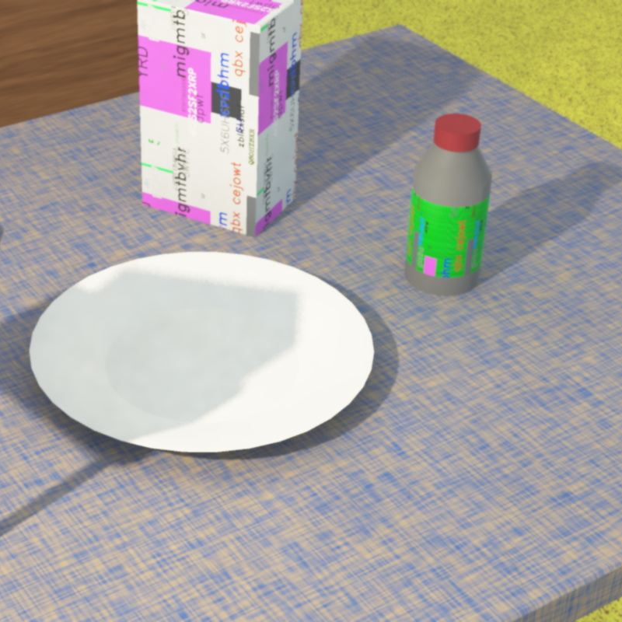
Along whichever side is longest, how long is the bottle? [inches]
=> 4.9 in.
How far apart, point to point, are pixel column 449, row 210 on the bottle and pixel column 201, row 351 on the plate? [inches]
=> 7.4 in.
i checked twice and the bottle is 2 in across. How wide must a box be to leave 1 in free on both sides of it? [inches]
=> 4 in.
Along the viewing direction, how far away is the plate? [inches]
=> 37.8 in.
